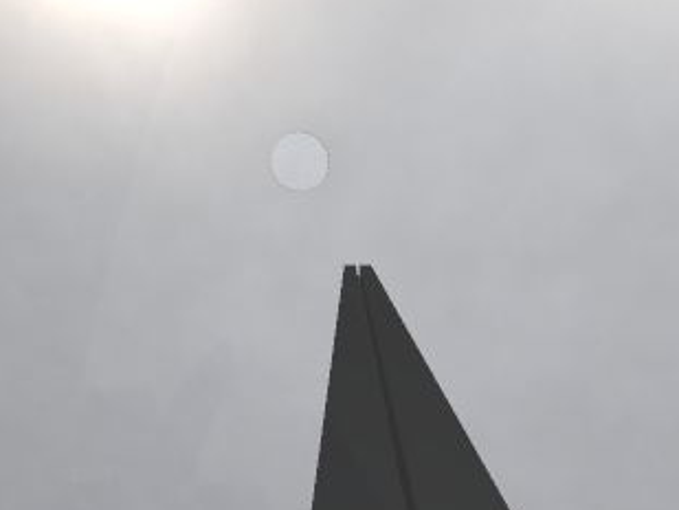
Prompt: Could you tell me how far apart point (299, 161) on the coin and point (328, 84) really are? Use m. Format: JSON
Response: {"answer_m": 0.033}

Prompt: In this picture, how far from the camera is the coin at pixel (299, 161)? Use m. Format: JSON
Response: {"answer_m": 0.233}

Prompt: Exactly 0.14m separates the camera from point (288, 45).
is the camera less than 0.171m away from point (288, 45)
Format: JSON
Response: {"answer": true}

